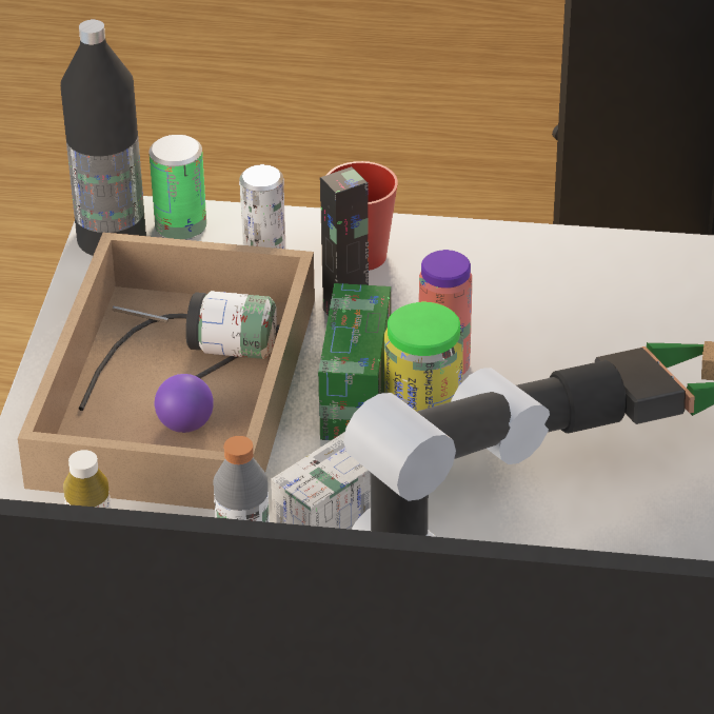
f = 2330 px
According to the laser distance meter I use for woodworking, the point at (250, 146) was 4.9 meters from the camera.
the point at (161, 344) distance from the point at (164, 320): 0.04 meters.
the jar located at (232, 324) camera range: 2.81 meters.
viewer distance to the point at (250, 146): 4.9 meters.
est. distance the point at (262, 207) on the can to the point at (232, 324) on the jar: 0.19 meters.
